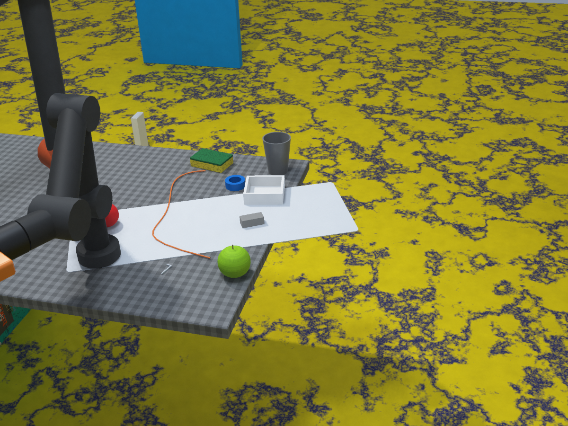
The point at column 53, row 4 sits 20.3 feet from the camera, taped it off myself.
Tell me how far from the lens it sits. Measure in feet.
The camera is 20.3 feet from the point at column 53, row 4.
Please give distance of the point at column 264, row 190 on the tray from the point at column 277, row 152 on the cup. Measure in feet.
0.4 feet
